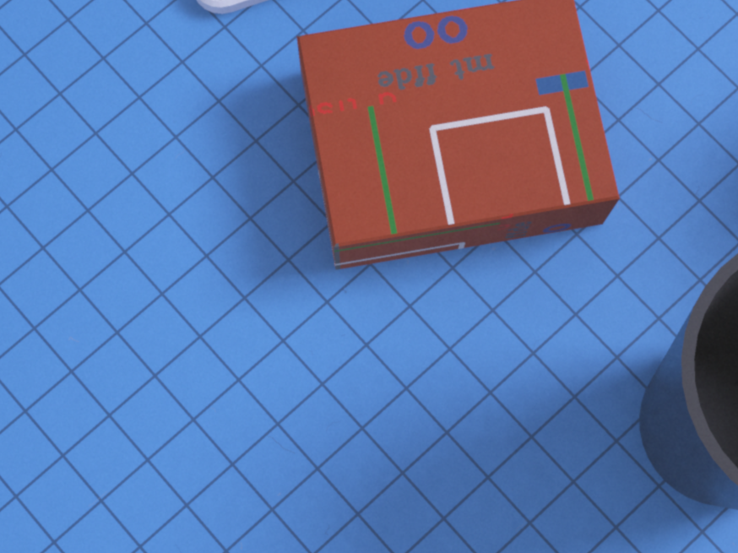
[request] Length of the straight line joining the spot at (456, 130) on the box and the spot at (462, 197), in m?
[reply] 0.021m
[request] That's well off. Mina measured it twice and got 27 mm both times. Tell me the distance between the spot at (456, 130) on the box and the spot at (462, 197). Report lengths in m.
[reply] 0.027m
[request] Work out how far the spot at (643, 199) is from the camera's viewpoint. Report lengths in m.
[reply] 0.547m
